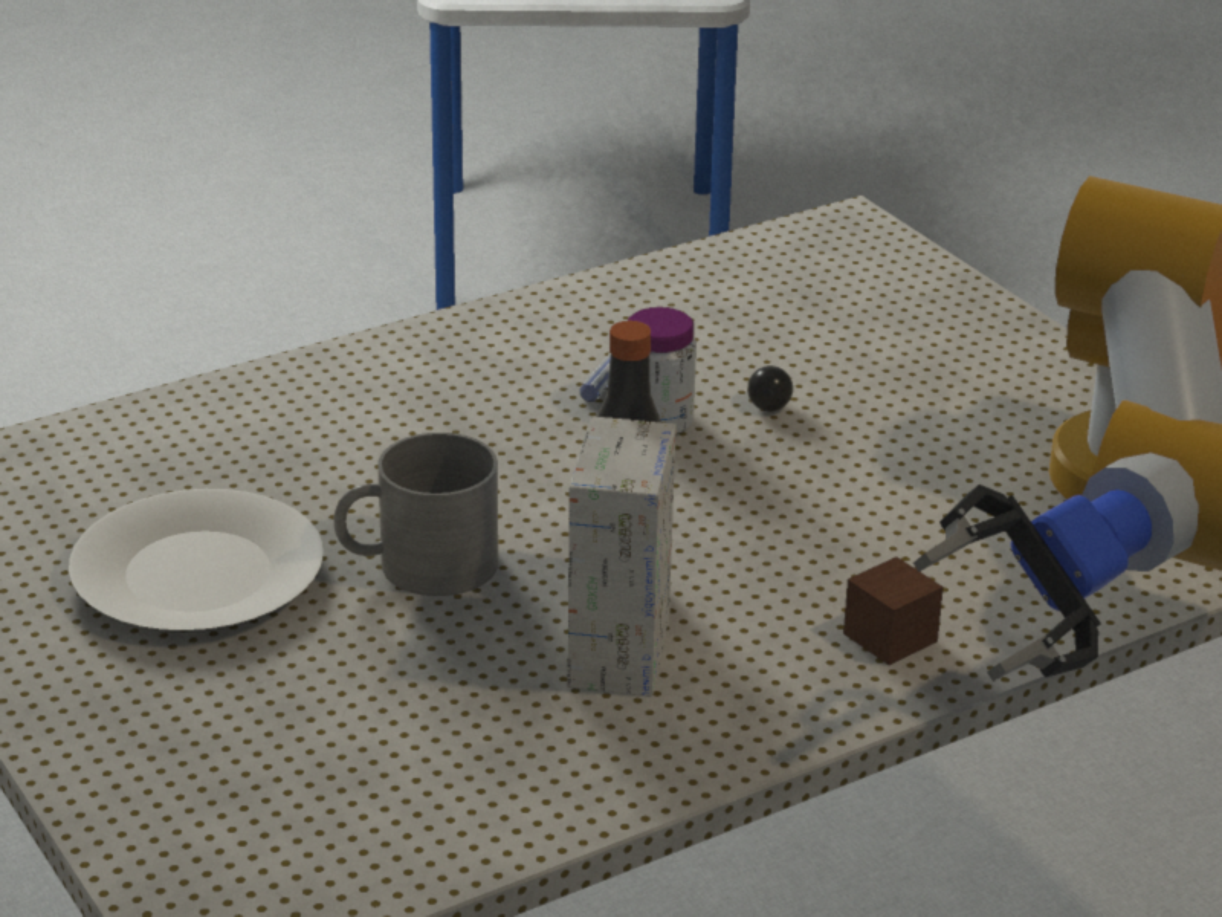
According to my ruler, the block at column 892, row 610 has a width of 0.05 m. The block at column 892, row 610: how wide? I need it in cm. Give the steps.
True span = 5.0 cm (from the question)
There's nothing to calculate: the width is 5.0 cm.
